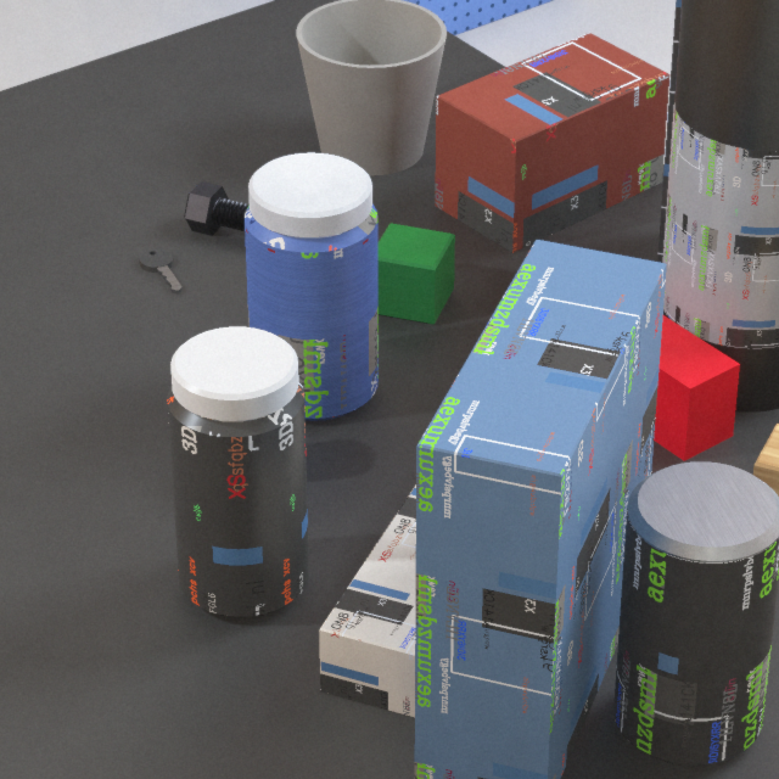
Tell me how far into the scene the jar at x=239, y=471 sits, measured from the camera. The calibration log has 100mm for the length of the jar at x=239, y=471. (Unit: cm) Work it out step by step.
Physical span = 10.0 cm (given)
Edges: (231, 328), (249, 616)
Apparent span = √((249 - 231)² + (616 - 328)²) = 289 px
Focal length ≈ 2610 px
Depth = focal length · physical span / apparent span = 2610 · 10.0 / 289 = 90.3 cm
